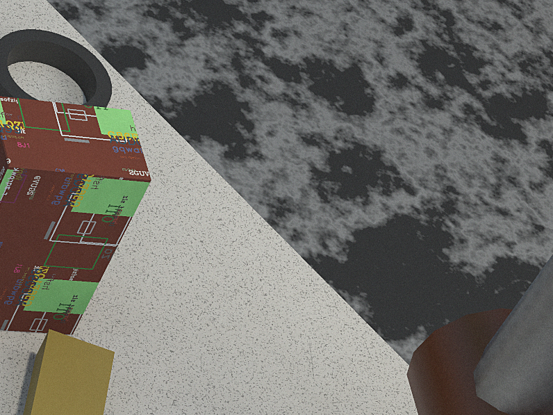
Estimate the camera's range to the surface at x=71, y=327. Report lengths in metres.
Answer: 1.73 meters
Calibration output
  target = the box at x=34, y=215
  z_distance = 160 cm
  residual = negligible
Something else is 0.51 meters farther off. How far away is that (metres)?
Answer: 2.11 meters
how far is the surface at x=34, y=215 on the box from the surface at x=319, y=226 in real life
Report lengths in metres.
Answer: 1.43 meters
